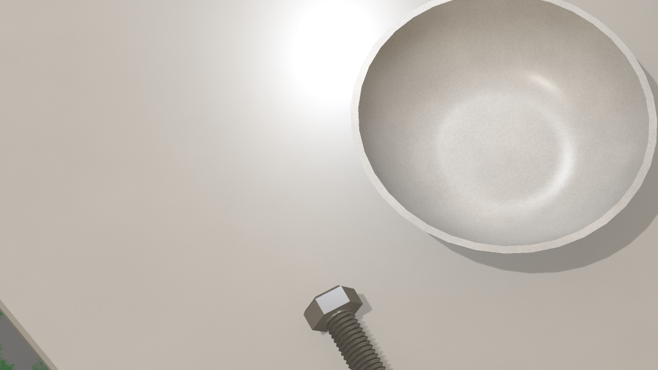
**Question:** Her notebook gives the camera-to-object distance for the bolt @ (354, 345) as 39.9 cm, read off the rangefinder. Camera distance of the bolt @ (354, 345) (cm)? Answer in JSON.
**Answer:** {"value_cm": 39.9}

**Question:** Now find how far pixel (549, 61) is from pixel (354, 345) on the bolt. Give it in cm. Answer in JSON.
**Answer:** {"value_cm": 12.6}

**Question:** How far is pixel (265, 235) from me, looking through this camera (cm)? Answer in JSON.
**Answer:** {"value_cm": 43}

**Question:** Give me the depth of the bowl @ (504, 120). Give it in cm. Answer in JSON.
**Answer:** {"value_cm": 44.4}

